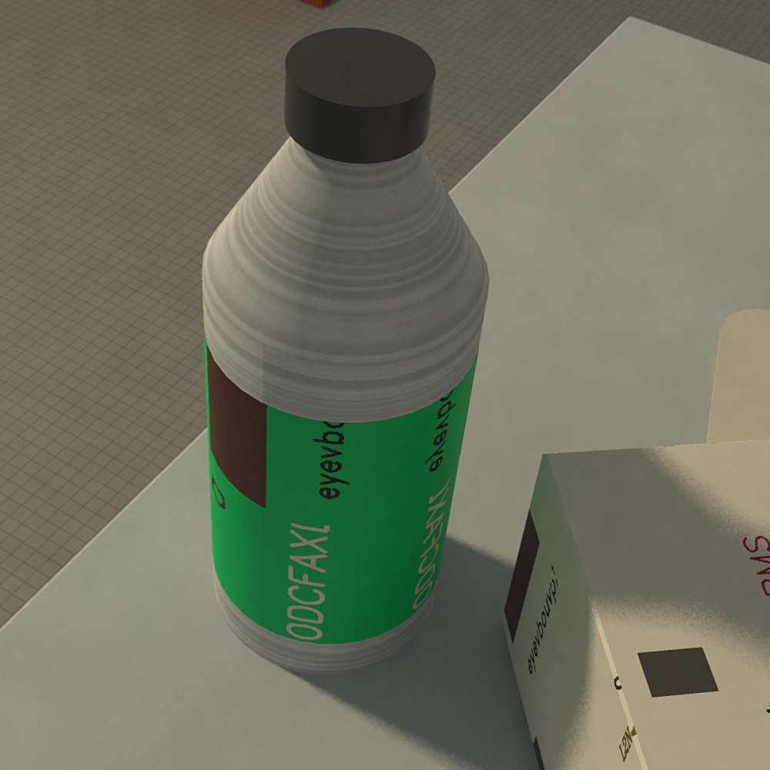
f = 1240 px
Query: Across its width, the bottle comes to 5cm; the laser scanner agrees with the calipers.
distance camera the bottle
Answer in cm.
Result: approximately 20.7 cm
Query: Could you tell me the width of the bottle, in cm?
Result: 5 cm
